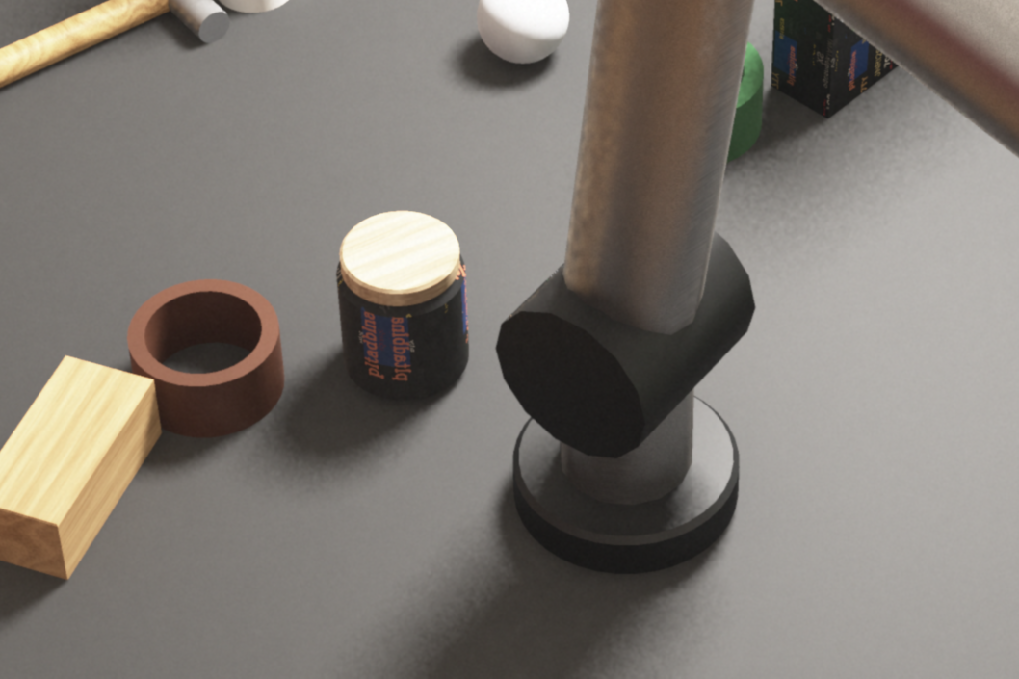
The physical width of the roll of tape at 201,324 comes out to 0.1 m.
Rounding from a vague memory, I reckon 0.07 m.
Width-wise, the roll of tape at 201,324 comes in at 0.1 m.
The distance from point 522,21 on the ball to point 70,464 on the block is 0.51 m.
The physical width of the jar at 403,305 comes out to 0.08 m.
